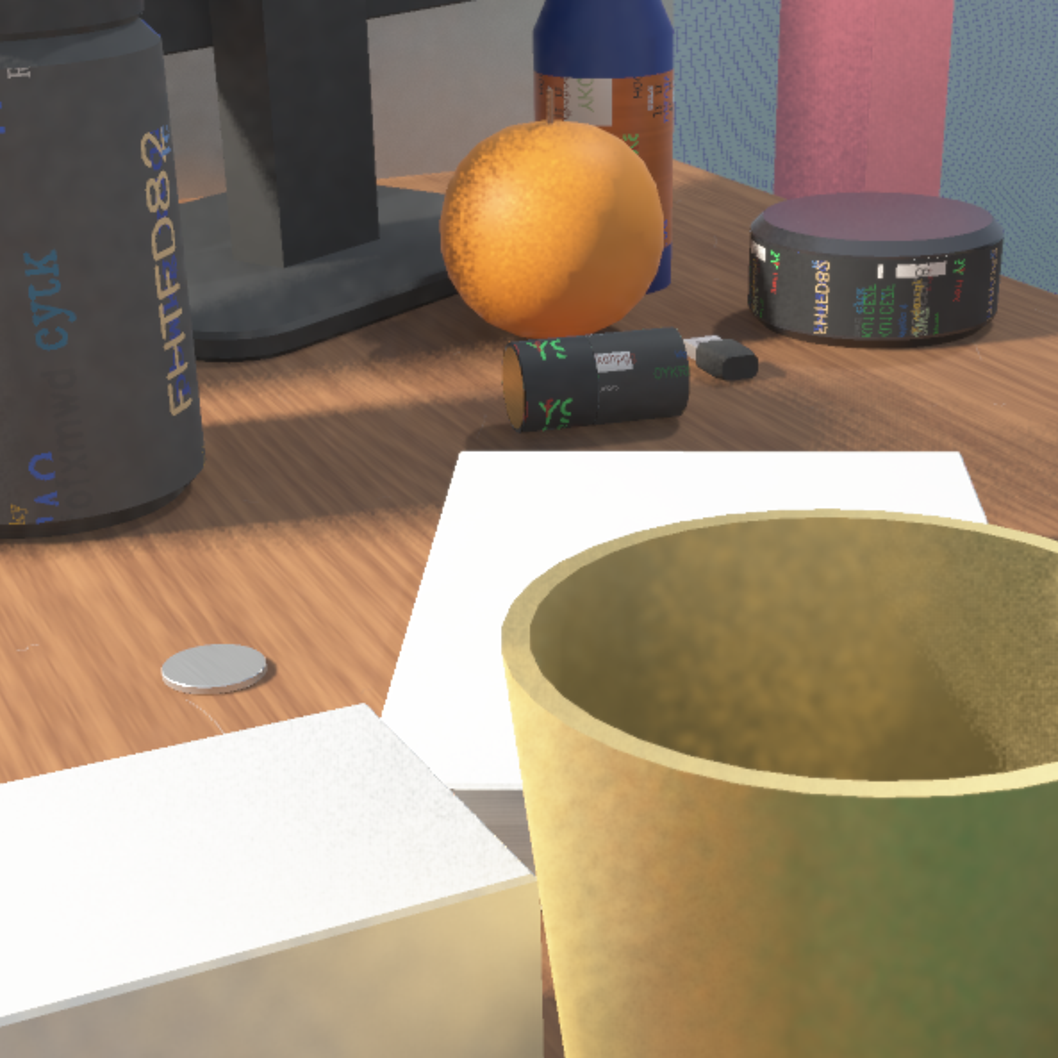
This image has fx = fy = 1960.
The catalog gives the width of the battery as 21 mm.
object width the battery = 21 mm
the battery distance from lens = 459 mm
